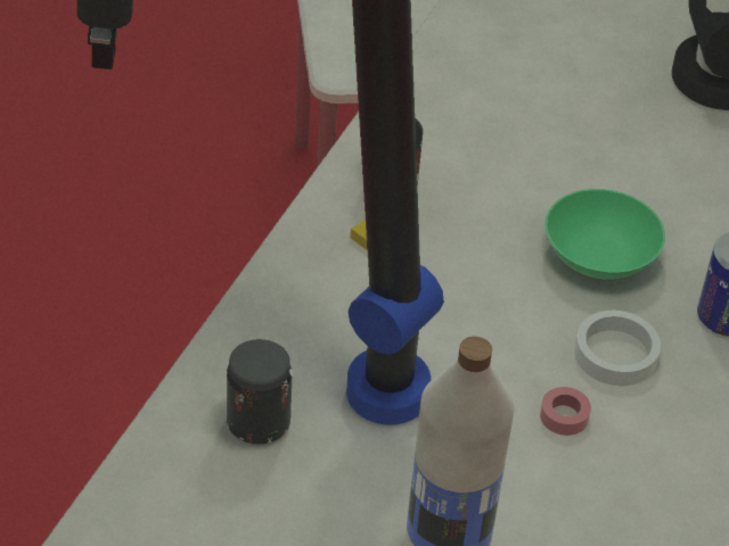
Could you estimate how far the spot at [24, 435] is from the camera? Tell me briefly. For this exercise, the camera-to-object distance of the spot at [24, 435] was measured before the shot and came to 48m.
About 2.91m, going by the photo. Is 48m a typo?
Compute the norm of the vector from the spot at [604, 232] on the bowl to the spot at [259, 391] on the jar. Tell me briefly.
approx 0.54m
